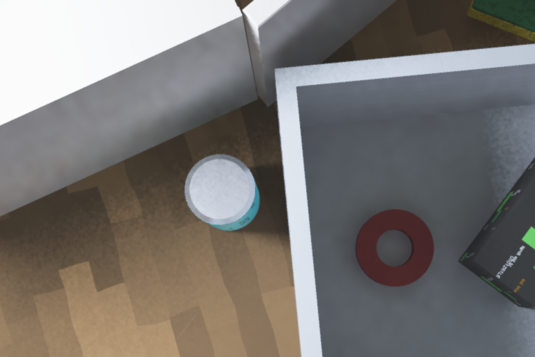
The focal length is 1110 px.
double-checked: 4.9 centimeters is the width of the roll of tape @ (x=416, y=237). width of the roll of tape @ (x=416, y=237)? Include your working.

Real size ≈ 4.9 cm (given)
No estimate is needed, so the answer is 4.9 cm.
